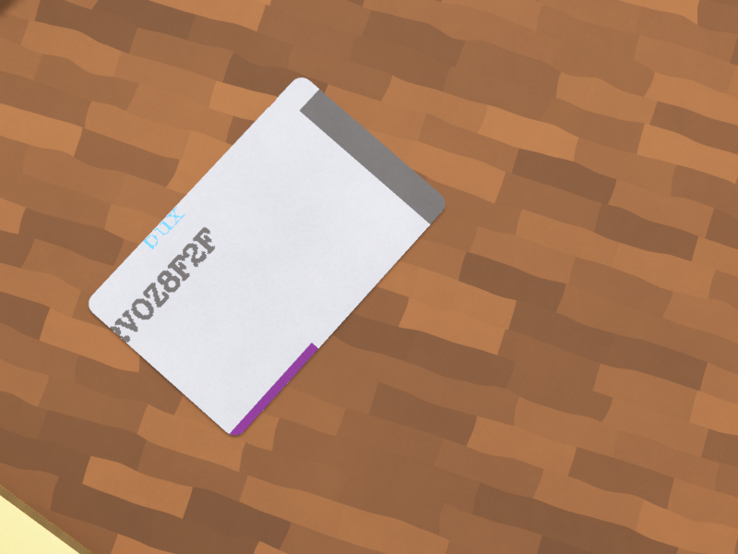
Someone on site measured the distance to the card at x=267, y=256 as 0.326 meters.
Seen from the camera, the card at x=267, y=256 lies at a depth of 0.326 meters.
